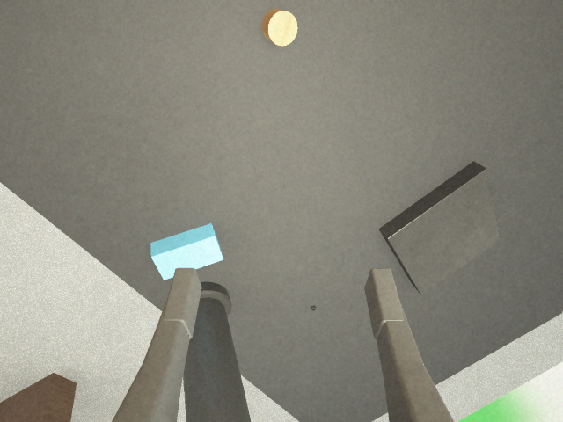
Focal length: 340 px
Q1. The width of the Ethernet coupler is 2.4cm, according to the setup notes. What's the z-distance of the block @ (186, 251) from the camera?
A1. Depth: 41.1cm.

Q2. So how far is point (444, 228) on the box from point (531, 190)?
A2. I get 21.7cm.

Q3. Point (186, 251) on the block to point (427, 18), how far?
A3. Roughly 38.5cm in a straight line.

